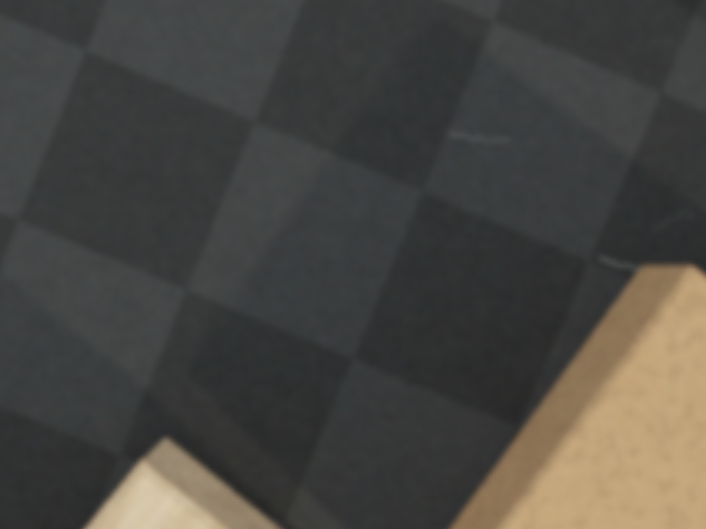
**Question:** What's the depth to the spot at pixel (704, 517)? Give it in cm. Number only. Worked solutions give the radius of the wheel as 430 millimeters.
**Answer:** 17

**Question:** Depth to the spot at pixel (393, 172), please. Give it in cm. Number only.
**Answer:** 19.9

